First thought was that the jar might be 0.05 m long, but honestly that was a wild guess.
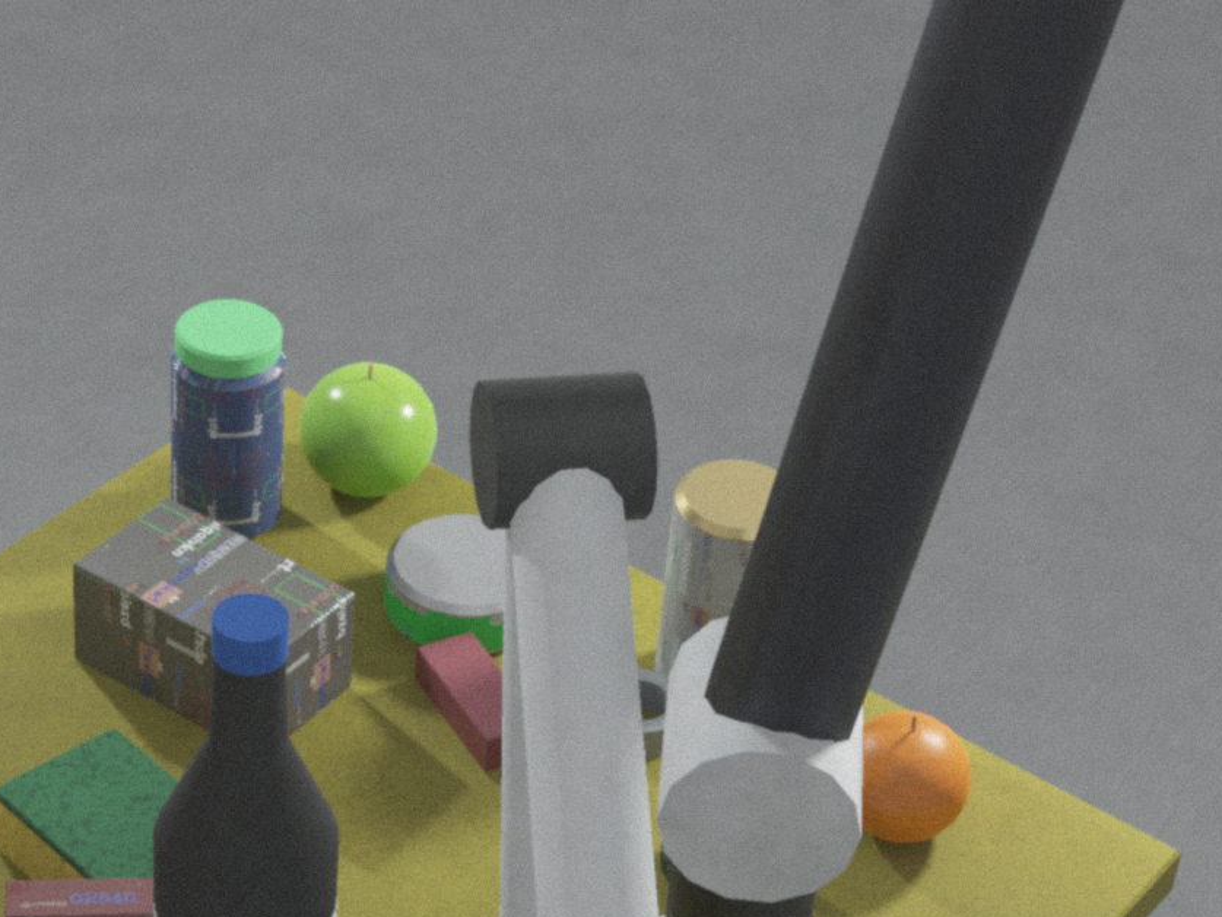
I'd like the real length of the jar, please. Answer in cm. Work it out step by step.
Distance ~ 177.8 cm
Edge pixels: (224, 525), (229, 299)
Span in pixels = sqrt((229 - 224)**2 + (525 - 299)**2) = 226 px
Focal length ~ 3320 px
Physical span = distance * span in pixels / focal length = 177.8 * 226 / 3320 = 12.1 cm
